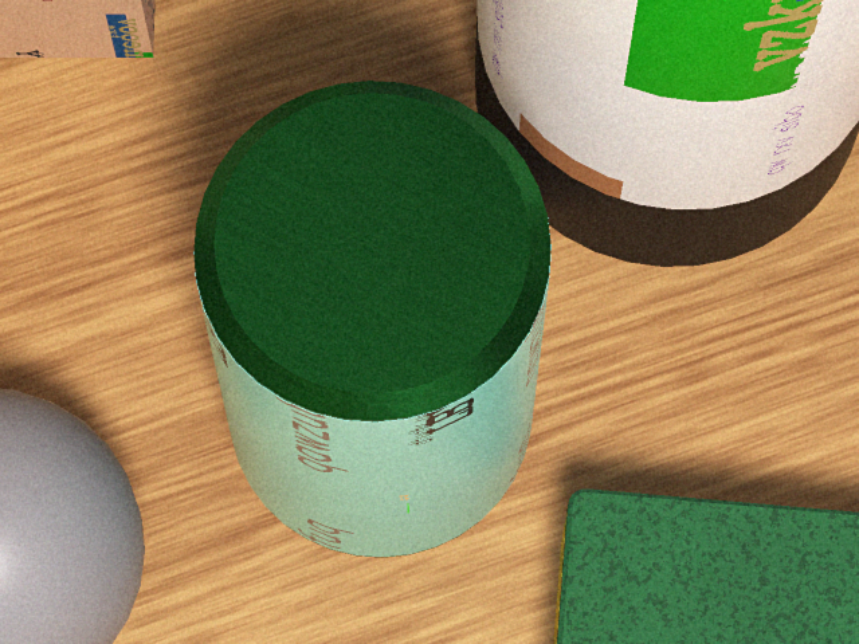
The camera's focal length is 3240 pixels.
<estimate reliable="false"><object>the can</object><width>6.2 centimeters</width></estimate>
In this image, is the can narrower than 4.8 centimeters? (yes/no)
no
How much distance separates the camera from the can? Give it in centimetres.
~59.1 centimeters
